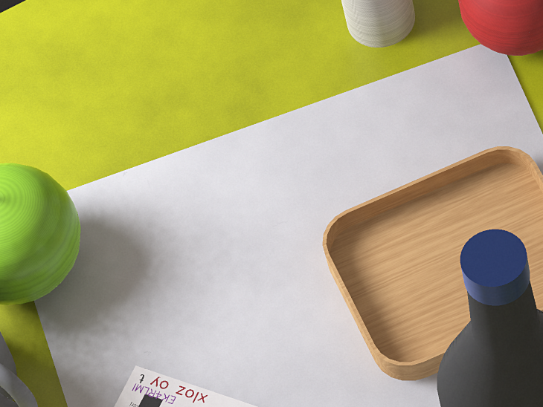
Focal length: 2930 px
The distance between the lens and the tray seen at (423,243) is 1.67 meters.
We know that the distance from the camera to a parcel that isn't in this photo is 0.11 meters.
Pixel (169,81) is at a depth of 1.76 meters.
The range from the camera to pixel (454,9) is 1.75 meters.
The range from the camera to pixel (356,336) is 1.64 meters.
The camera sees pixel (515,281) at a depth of 1.3 meters.
